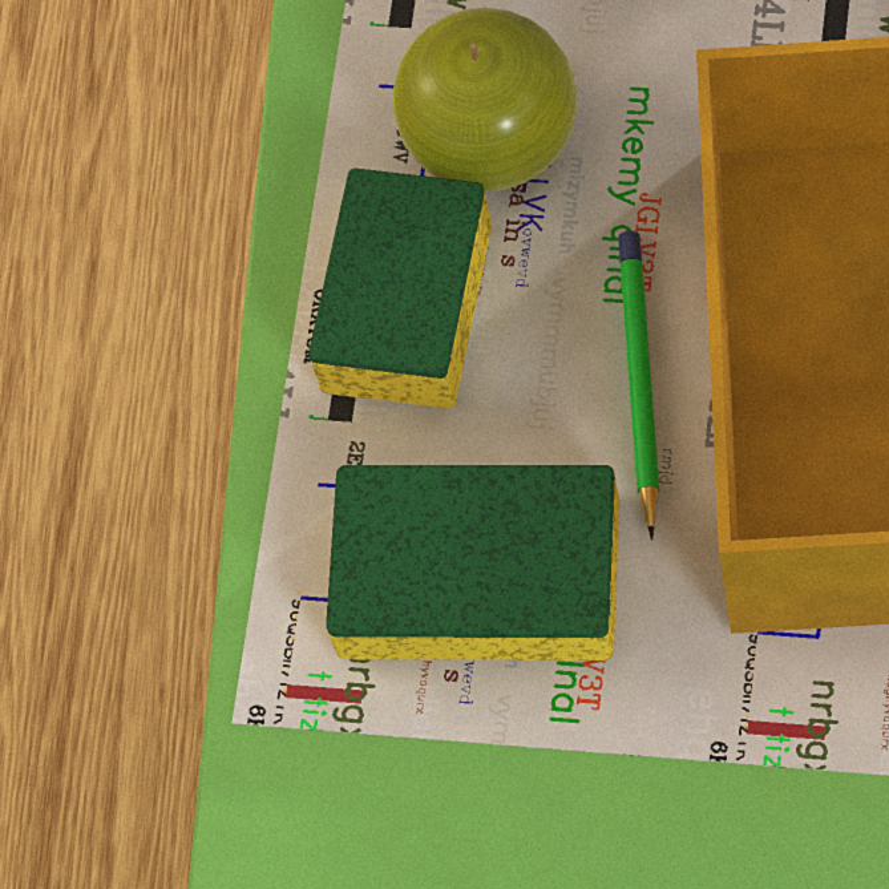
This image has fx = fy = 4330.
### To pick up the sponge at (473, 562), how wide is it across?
0.08 m

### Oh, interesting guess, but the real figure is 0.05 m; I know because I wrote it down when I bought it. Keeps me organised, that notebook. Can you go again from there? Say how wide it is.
0.05 m

